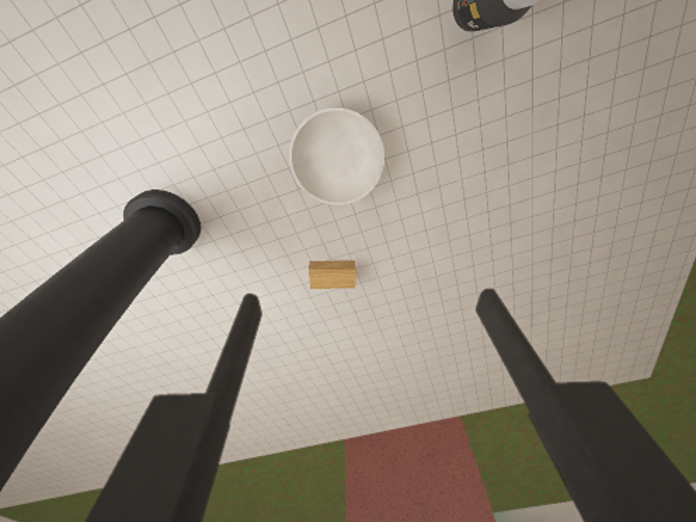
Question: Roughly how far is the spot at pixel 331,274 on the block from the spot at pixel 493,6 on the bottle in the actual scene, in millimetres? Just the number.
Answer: 333

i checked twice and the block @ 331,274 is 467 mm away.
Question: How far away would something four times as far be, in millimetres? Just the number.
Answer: 1868

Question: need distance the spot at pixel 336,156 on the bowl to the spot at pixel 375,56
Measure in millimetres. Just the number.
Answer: 117

